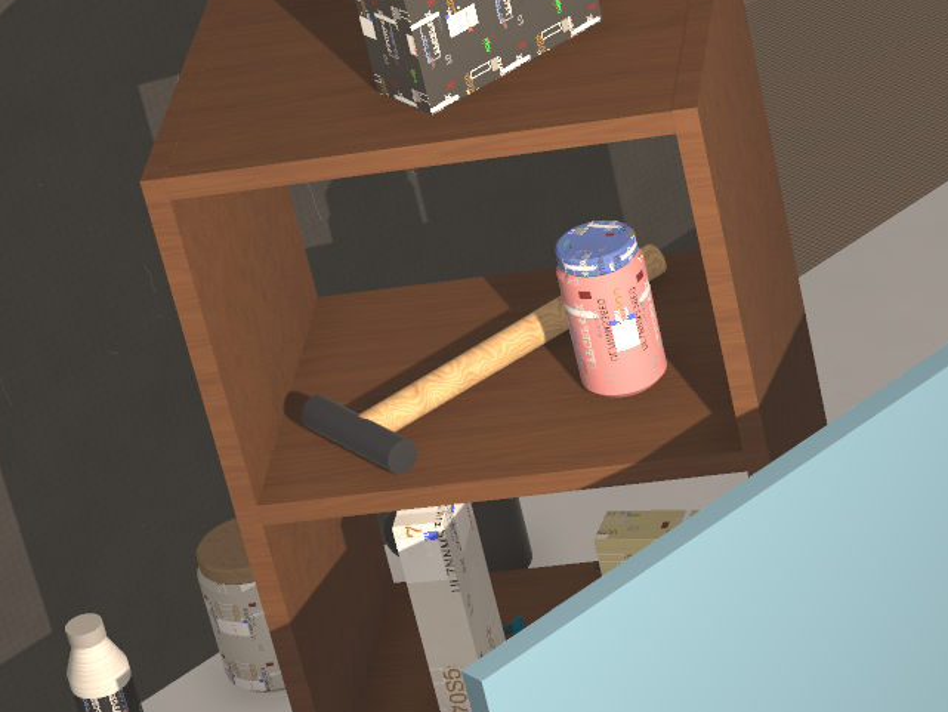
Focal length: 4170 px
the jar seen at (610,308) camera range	3.02 meters.
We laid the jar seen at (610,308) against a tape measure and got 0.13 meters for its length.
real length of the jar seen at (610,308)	0.13 meters.
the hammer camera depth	3.12 meters.
